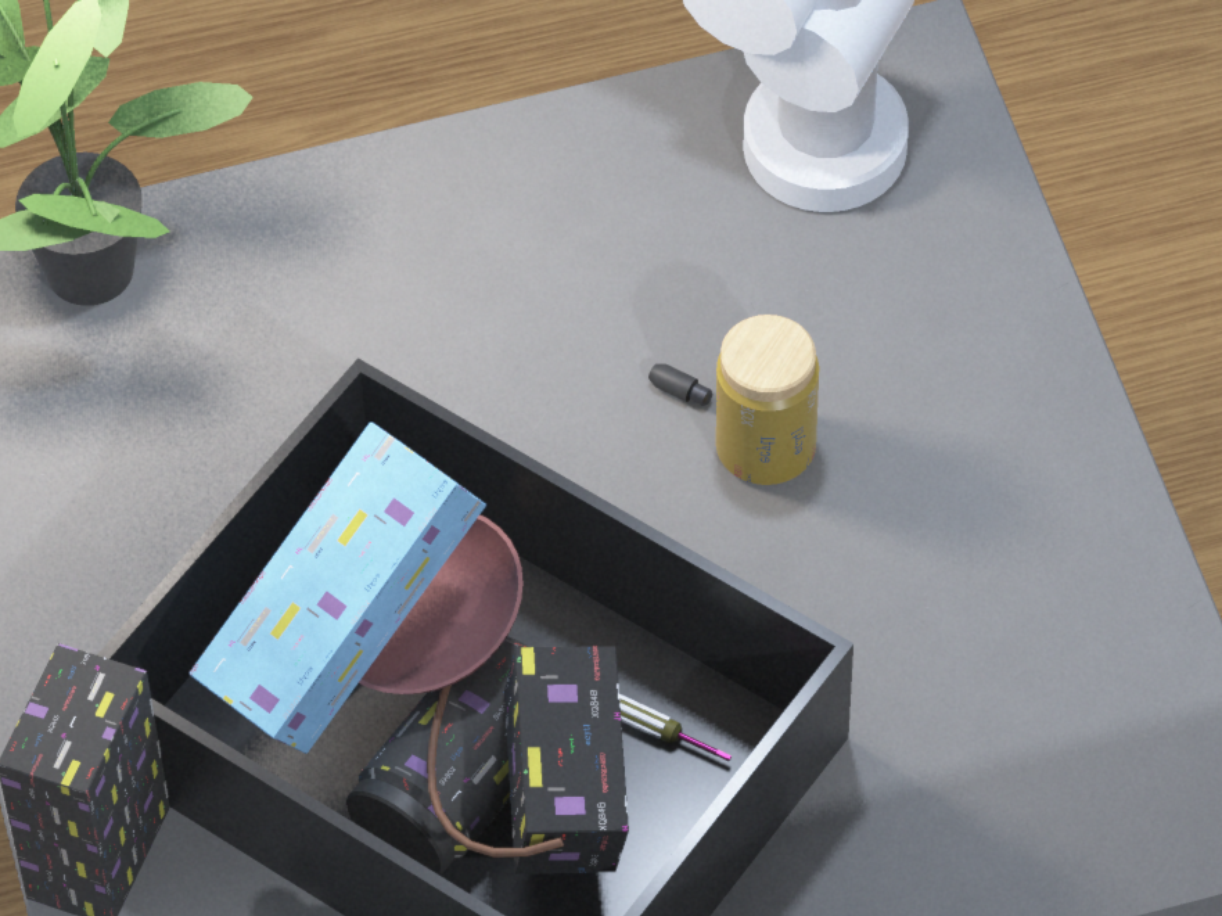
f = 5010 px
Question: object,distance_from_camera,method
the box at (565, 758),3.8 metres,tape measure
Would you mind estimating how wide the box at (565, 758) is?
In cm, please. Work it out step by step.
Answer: Distance from the camera ≈ 380.0 cm (as stated)
Edge pixels: (508, 763), (623, 756)
Size in pixels = √((623 − 508)² + (763 − 756)²) = 115 px
Real size = distance from the camera × size in pixels ÷ focal length = 380.0 × 115 ÷ 5010 = 8.7 cm
